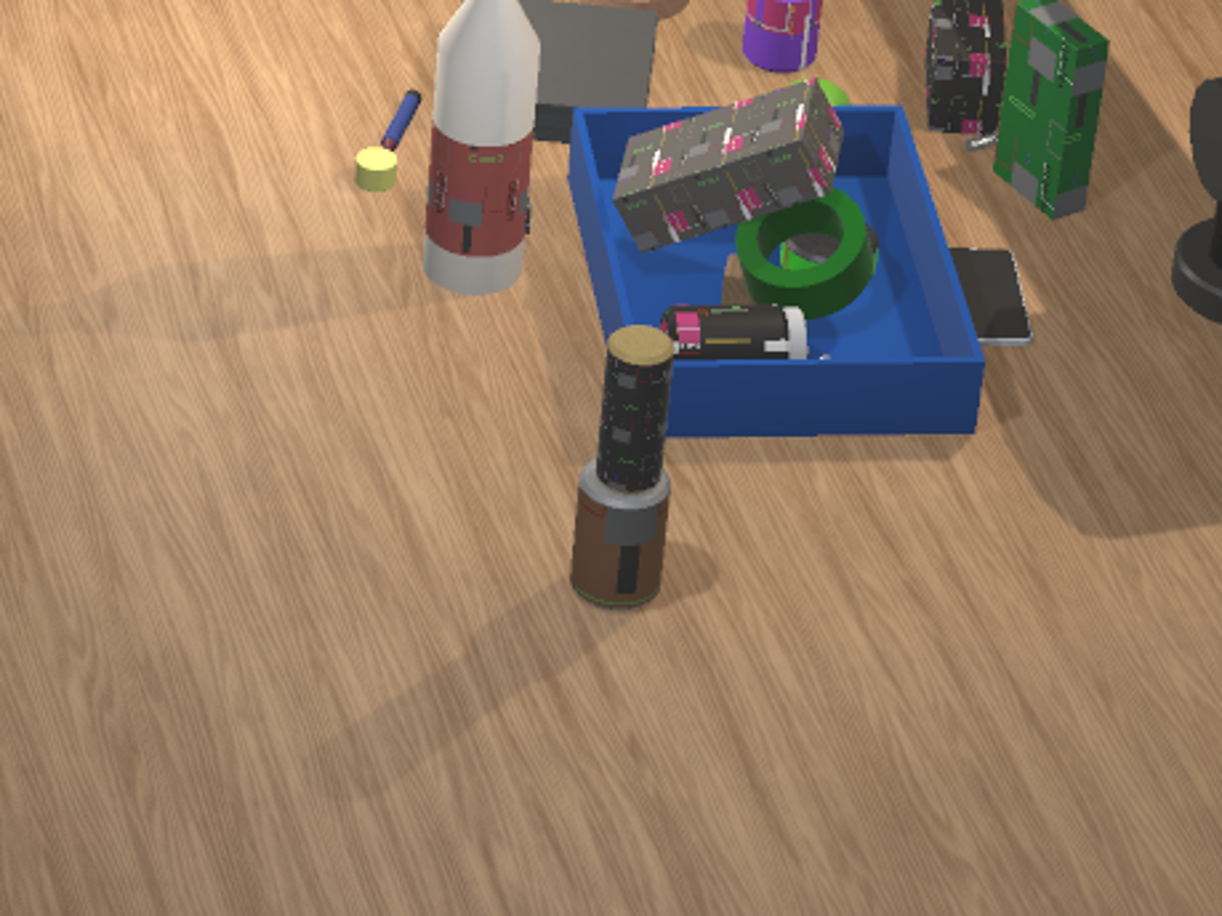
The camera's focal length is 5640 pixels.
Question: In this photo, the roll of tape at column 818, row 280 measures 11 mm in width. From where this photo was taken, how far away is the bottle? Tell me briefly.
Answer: The depth is 485 centimetres.

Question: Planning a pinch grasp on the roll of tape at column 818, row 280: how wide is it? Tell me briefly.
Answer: About 11 centimetres, going by the photo. Is 11 mm a typo?

